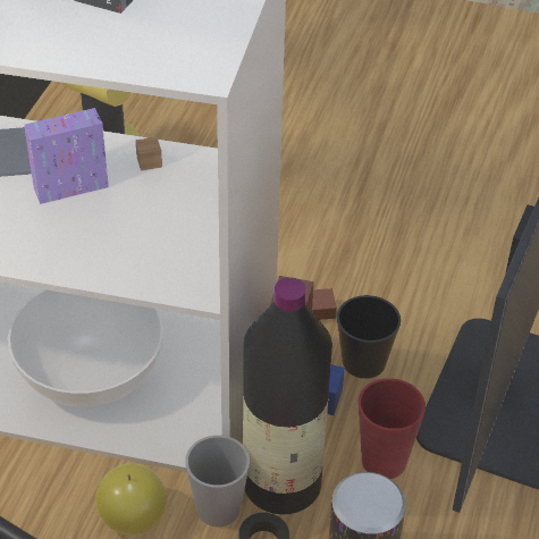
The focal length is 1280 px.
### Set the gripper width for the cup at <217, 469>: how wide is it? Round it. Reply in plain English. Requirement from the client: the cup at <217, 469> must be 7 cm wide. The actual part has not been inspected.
Approximately 6 cm.

